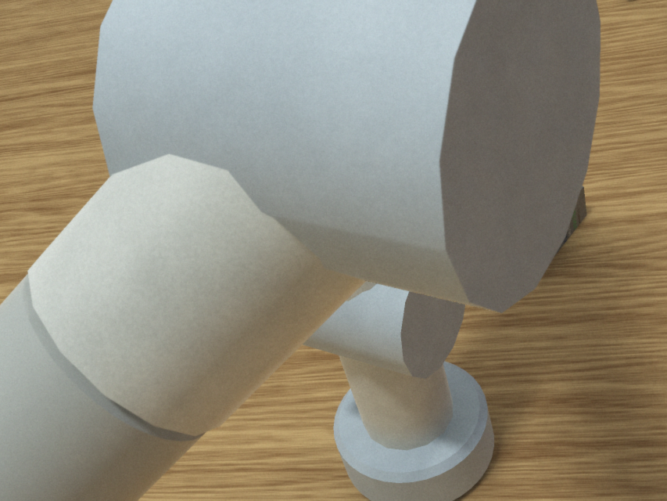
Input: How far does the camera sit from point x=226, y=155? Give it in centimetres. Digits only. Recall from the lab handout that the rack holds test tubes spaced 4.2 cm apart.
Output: 17.6
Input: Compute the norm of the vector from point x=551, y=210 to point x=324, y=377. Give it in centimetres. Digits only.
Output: 47.9
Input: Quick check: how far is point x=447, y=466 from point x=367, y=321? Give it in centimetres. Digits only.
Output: 11.7
